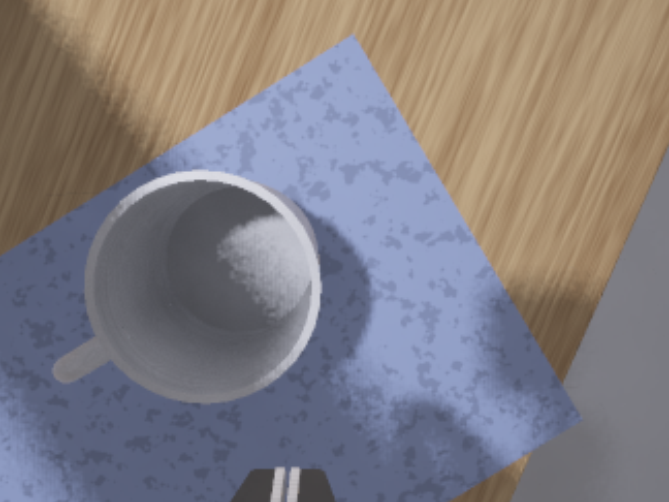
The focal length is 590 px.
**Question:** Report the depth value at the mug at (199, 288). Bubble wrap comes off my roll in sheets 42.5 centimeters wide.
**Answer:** 28.8 centimeters

